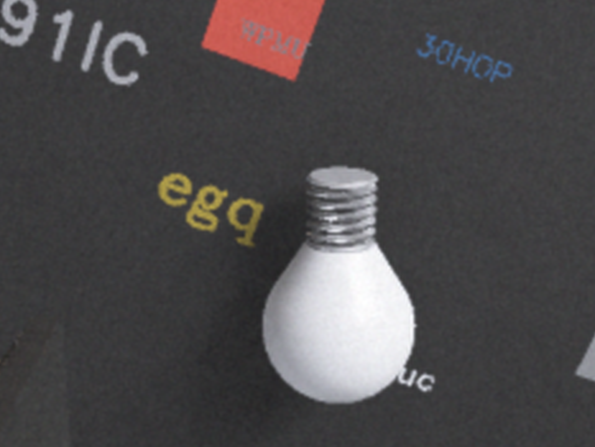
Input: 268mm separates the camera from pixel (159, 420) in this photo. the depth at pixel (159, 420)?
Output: 268mm
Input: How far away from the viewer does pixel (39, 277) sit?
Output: about 255mm
